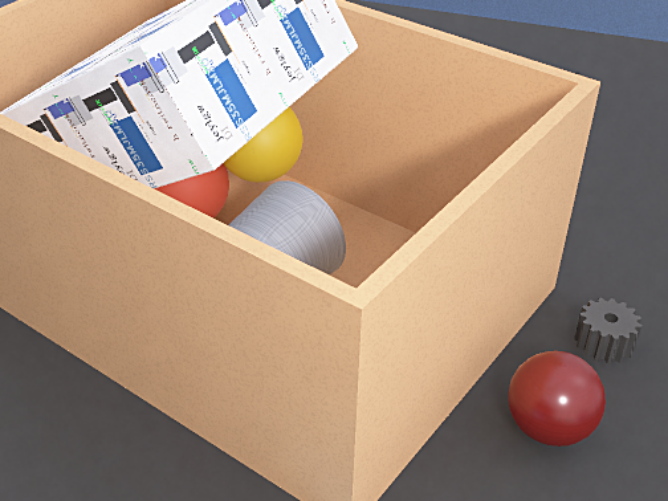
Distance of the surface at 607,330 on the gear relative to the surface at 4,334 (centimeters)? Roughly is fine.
41
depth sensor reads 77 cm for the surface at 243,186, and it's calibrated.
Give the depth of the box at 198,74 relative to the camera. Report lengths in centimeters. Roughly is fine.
51
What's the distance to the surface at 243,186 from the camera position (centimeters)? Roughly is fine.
77
